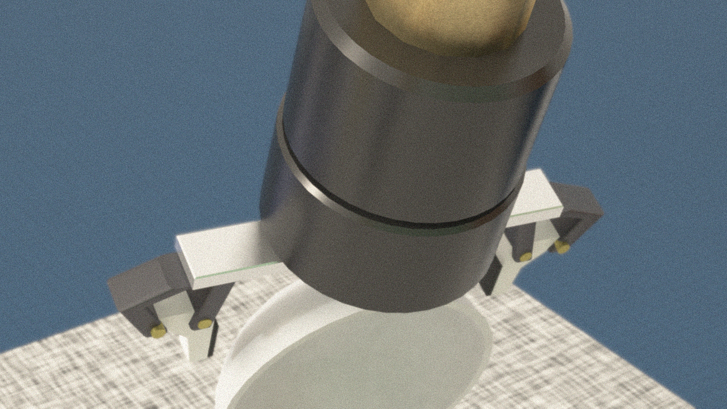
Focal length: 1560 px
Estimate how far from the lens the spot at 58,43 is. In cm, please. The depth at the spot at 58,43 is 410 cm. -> 410 cm
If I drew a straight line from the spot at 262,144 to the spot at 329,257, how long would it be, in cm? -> 297.5 cm
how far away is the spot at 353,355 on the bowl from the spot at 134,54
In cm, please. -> 334 cm
